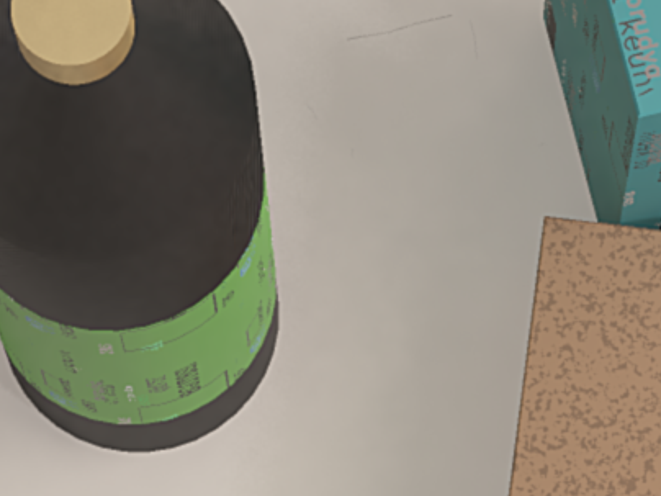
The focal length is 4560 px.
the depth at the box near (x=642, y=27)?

roughly 128.5 cm

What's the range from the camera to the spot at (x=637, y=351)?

roughly 137.2 cm

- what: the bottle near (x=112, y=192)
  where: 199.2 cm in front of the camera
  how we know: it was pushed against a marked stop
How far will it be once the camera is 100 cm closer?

99.2 cm

